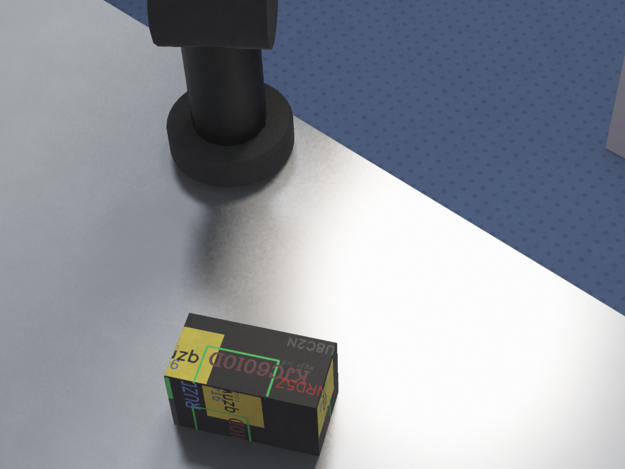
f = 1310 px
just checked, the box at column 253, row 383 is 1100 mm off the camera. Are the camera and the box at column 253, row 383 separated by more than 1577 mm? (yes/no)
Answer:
No
